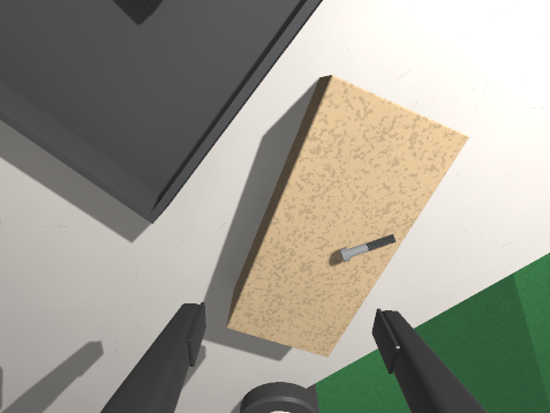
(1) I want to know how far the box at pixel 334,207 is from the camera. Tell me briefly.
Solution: Roughly 0.192 metres.
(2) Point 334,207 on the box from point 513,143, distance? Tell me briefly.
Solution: Roughly 0.147 metres.
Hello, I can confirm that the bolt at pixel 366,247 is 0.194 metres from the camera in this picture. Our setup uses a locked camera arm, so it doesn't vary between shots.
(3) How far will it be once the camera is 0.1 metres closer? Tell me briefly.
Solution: It works out to 0.094 metres.
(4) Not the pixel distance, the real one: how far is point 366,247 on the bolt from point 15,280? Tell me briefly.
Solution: I get 0.302 metres.
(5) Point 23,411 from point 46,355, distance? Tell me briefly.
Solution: Straight line: 0.103 metres.
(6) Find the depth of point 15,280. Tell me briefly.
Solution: 0.267 metres from the camera.
